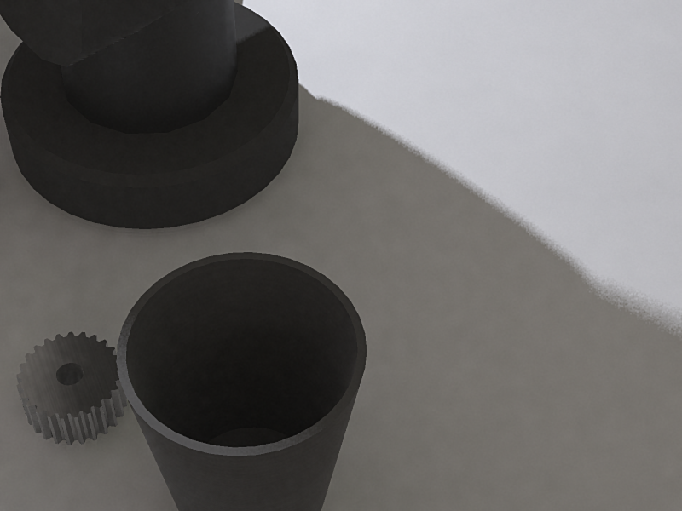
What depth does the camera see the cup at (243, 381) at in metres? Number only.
0.463
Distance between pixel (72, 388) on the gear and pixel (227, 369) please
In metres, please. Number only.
0.064
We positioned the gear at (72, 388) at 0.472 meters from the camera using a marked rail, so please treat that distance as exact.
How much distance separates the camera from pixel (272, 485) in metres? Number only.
0.394
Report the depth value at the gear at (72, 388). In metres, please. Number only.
0.472
